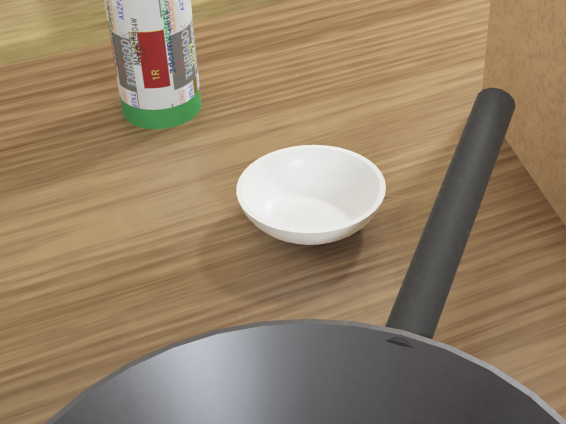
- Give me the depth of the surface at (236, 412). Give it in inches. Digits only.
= 17.4
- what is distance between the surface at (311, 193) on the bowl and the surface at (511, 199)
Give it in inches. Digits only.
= 4.6
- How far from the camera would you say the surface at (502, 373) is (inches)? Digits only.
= 16.2
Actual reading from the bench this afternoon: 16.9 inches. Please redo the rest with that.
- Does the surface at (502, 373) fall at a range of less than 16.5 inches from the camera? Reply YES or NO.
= NO
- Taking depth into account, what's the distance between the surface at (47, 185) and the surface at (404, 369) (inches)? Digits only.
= 11.4
